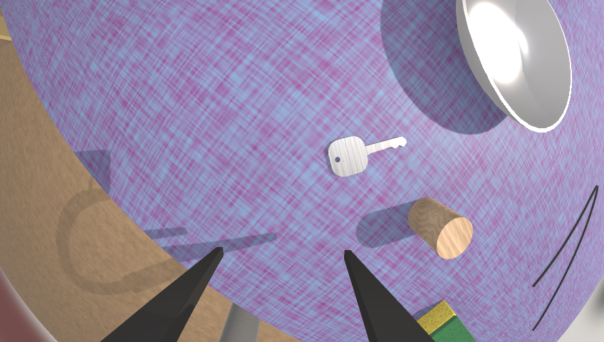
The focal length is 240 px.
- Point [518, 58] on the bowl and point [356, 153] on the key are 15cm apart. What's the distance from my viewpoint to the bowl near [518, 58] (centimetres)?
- 11.4cm
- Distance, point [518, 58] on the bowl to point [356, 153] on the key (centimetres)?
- 15cm
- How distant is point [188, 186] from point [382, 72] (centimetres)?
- 12.7cm
